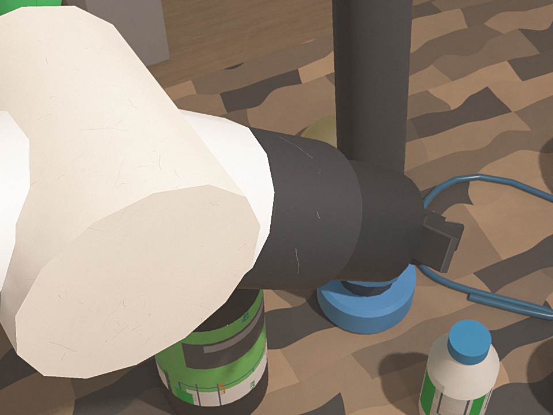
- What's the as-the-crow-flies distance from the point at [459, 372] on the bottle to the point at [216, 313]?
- 18.8 cm
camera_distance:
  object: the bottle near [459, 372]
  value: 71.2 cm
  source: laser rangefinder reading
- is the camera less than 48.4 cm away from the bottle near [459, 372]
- no
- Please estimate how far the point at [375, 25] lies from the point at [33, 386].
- 43.5 cm
